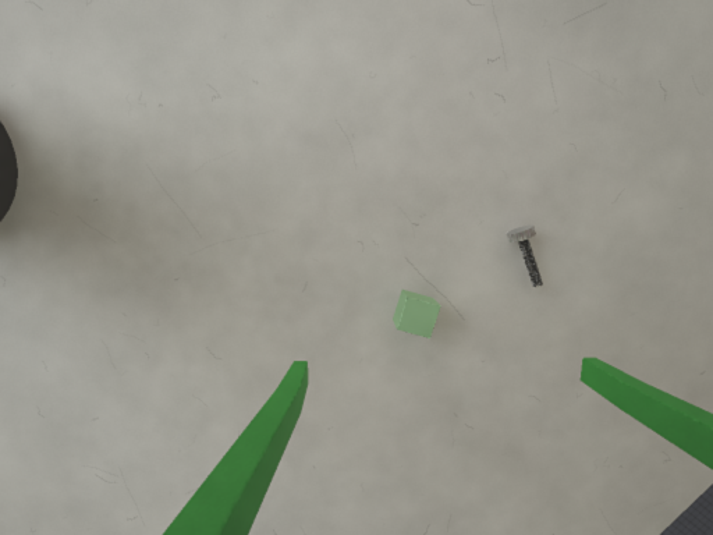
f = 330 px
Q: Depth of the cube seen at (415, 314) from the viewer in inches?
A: 7 inches
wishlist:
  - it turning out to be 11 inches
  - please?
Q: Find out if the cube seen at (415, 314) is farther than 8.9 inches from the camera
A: no
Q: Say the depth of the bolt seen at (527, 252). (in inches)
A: 7.2 inches
